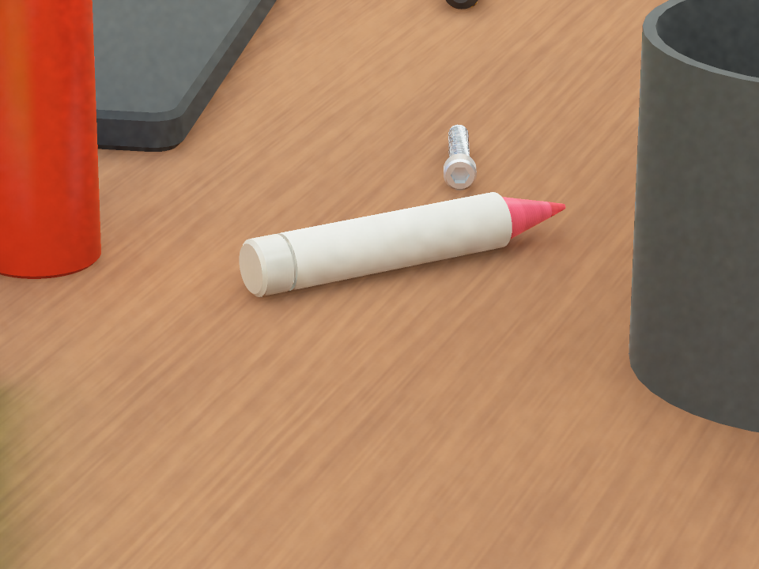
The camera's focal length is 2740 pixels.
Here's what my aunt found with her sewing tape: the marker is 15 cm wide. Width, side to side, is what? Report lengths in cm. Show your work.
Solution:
15 cm can't be right, so I'll go by the picture.
Depth ≈ 70.7 cm
Opposite edges: (397, 210), (408, 266)
Span in the image = √((408 − 397)² + (266 − 210)²) = 57 px
Physical span = depth × span in the image ÷ focal length = 70.7 × 57 ÷ 2740 = 1.5 cm
